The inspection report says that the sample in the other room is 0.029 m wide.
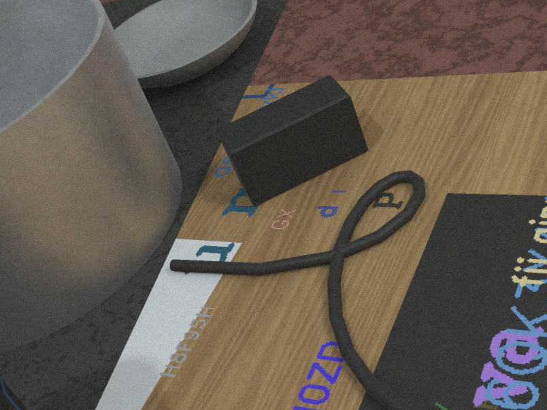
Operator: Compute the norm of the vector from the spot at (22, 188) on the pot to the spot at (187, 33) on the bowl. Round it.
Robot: About 0.25 m, straight-line.
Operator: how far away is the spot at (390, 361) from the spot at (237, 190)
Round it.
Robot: That's roughly 0.14 m.
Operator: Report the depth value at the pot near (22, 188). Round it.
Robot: That's 0.34 m.
